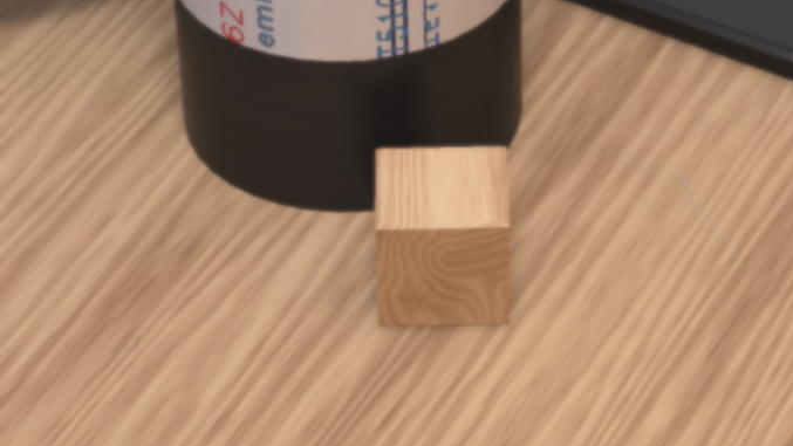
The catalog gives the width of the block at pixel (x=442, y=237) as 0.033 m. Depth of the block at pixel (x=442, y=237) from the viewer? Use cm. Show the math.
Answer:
True span ≈ 3.3 cm (as stated)
Endpoints: (376, 237), (509, 235)
Span in the image = √((509 - 376)² + (237 - 235)²) = 133 px
Focal length ≈ 3470 px
Distance from the camera = focal length × true span / span in the image = 3470 × 3.3 / 133 = 86.1 cm
